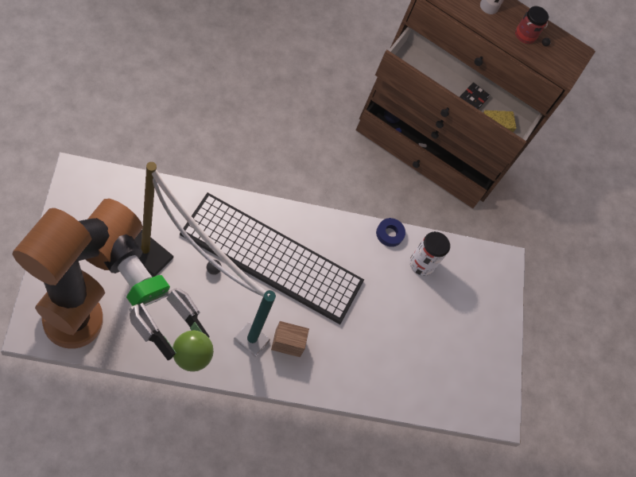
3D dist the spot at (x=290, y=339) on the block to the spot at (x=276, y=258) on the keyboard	0.22 m
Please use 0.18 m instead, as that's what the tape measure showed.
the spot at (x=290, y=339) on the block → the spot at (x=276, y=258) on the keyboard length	0.18 m
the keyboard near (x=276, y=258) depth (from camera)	1.77 m
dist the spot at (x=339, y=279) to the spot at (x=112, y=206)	0.5 m
